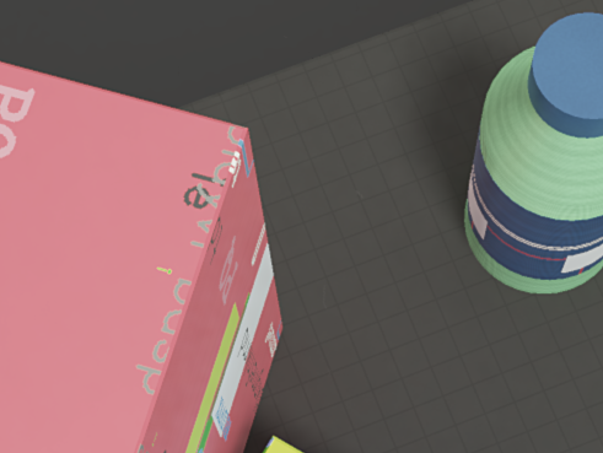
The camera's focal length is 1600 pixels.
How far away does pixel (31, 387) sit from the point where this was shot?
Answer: 13.3 inches
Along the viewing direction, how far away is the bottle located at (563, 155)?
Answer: 16.7 inches
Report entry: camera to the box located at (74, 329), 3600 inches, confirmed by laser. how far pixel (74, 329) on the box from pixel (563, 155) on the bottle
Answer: 5.9 inches
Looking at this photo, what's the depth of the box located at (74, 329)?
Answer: 3600 inches can't be right. It looks like about 13.5 inches.
